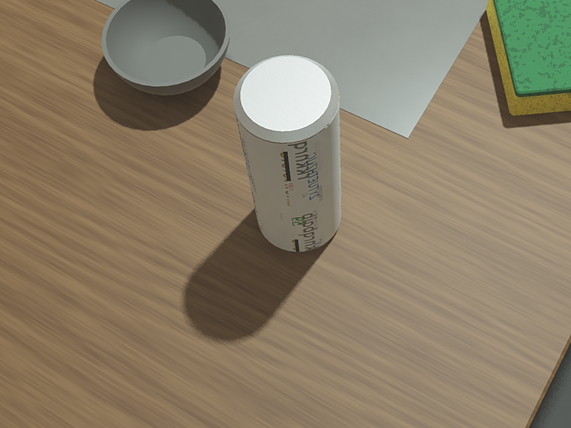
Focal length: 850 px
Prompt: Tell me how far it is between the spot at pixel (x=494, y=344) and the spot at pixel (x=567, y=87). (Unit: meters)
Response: Roughly 0.17 m

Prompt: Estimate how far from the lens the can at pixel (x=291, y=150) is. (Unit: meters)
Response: Roughly 0.42 m

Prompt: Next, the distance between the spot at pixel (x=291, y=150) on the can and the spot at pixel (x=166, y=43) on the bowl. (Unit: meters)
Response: Roughly 0.23 m

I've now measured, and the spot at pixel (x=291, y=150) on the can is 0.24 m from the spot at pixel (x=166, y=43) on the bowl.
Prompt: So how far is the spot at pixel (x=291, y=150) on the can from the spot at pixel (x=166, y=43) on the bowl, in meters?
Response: 0.24 m

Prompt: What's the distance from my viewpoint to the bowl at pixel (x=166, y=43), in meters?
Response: Roughly 0.65 m

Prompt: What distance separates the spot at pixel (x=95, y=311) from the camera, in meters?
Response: Roughly 0.55 m

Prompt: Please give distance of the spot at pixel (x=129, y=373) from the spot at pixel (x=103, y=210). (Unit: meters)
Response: Roughly 0.12 m

